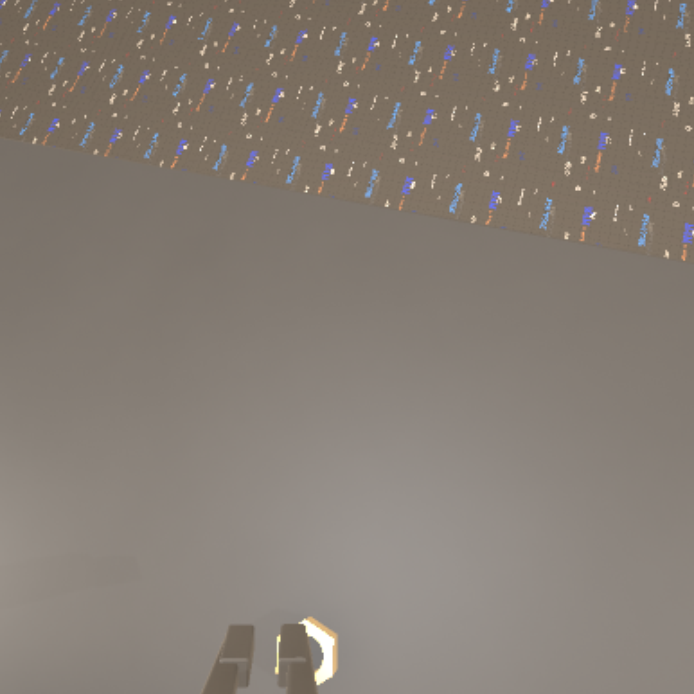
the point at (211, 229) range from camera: 26 centimeters
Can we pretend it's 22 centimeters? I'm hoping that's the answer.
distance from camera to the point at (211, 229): 26 centimeters
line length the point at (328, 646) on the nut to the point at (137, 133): 123 centimeters
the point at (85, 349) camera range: 25 centimeters
